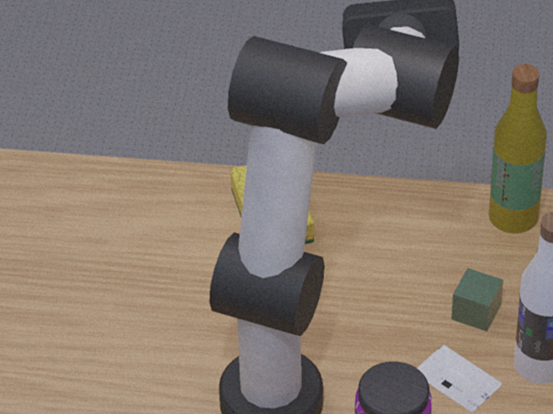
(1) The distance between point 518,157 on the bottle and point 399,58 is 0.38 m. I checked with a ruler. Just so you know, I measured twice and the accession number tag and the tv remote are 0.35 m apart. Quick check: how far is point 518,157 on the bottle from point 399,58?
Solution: 0.38 m, going by the figure you gave.
